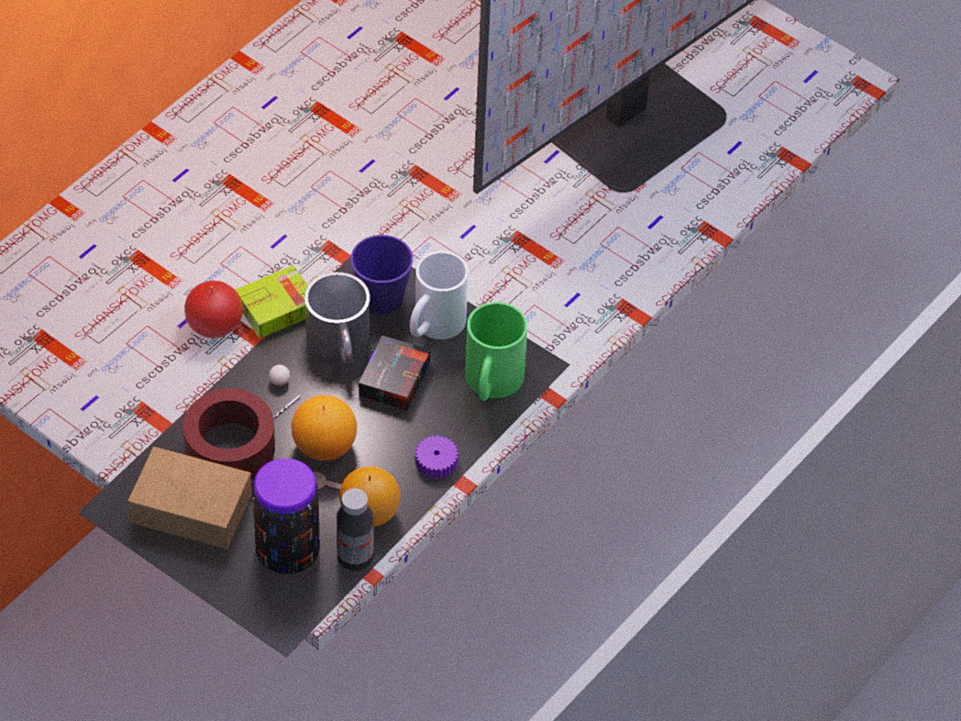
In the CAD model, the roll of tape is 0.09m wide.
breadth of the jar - 0.06m
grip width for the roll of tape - 0.09m
